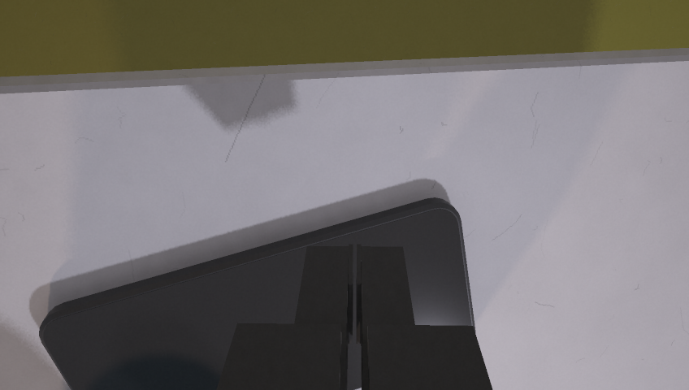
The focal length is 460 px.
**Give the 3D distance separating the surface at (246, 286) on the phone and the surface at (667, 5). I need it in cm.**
~124.2 cm

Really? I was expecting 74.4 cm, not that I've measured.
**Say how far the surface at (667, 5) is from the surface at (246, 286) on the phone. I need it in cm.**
~124.2 cm

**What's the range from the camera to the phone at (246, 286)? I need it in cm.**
~16.7 cm

